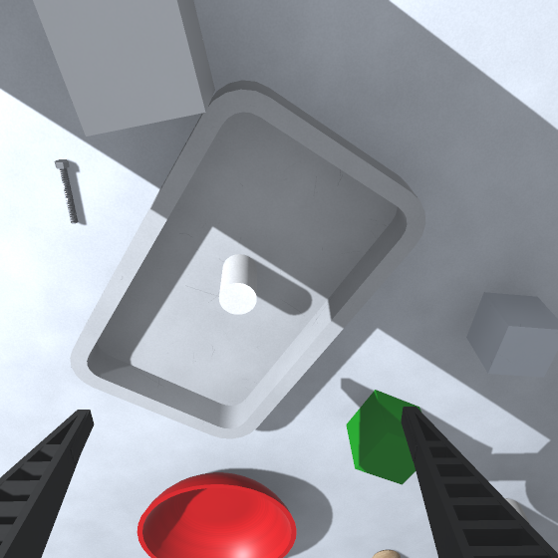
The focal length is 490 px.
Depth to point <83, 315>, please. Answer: 0.232 m.
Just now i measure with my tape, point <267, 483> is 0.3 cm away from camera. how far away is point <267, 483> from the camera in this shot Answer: About 0.3 m, going by the photo. Is 0.3 cm a typo?
